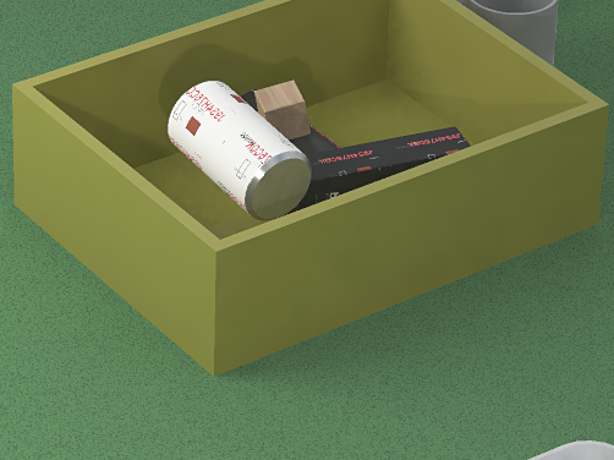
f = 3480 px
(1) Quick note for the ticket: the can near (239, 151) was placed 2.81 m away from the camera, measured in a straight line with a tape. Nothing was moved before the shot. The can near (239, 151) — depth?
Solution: 2.81 m
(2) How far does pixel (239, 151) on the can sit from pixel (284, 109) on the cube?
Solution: approximately 0.15 m
